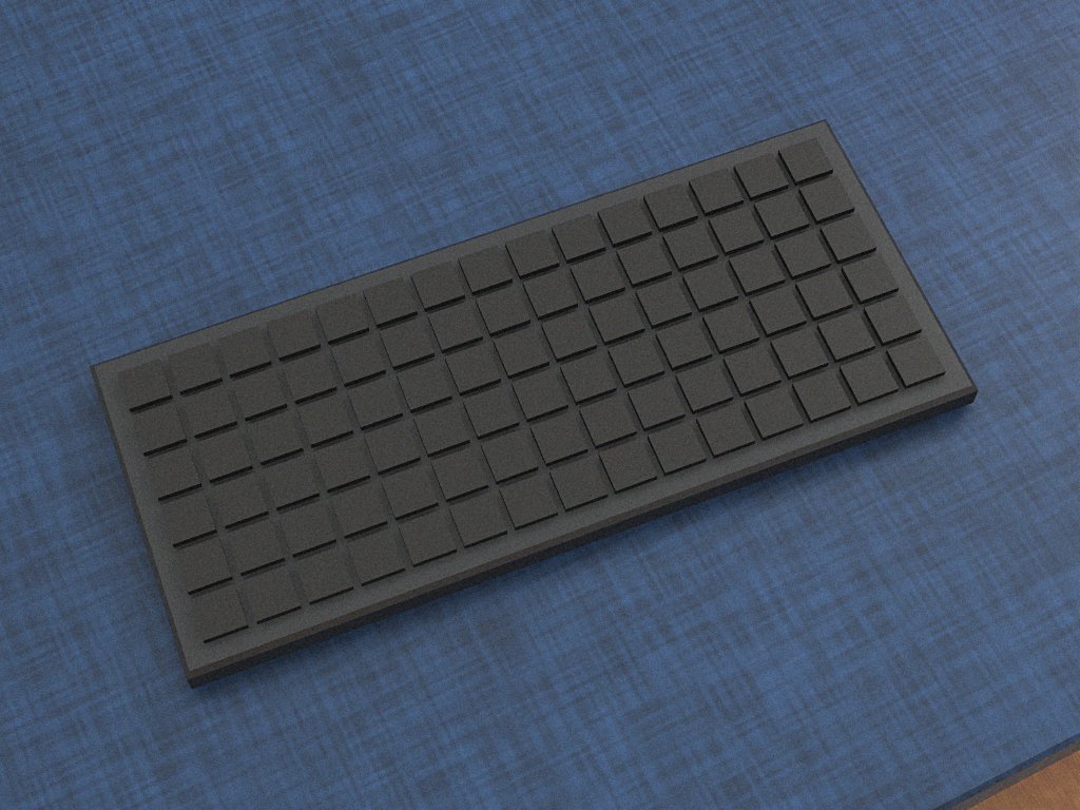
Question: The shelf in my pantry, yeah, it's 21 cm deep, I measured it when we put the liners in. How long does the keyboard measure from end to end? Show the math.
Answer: Distance from the camera ≈ 65.5 cm
Edges: (139, 528), (908, 266)
Apparent size = √((908 - 139)² + (528 - 266)²) = 812 px
Focal length ≈ 1790 px
Actual size = distance from the camera × apparent size / focal length = 65.5 × 812 / 1790 = 29.7 cm
